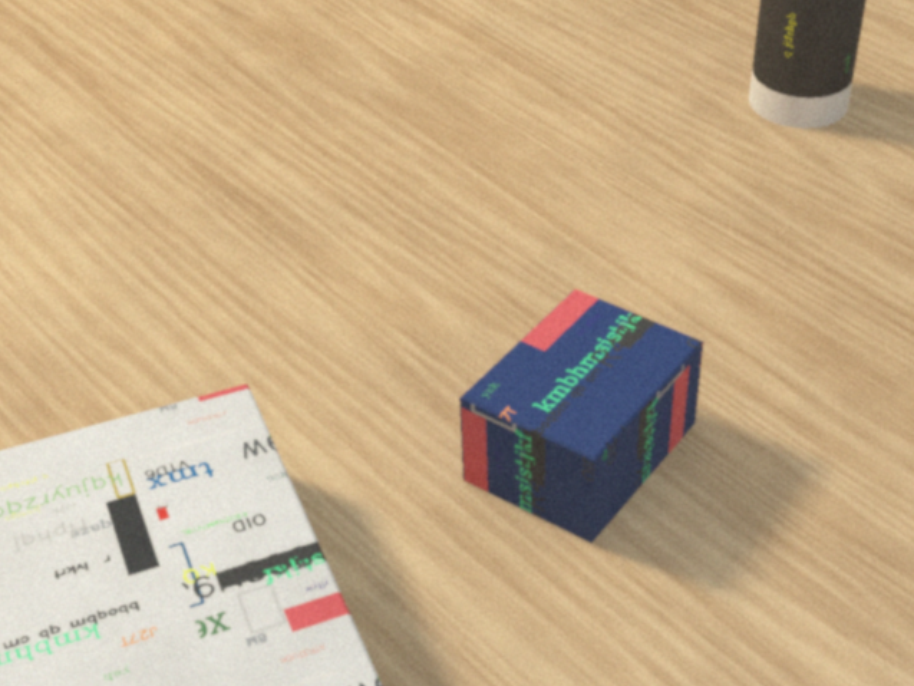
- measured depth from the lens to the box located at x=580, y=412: 0.446 m
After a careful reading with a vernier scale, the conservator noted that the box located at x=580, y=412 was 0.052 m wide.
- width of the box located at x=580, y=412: 0.052 m
